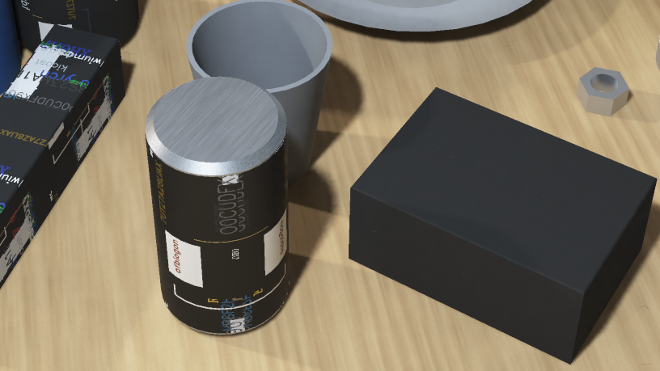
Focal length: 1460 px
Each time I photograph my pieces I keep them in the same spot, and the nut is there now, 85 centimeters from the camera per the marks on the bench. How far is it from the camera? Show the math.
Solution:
Distance ≈ 85.0 cm (from the question)
So the depth is 85.0 cm.
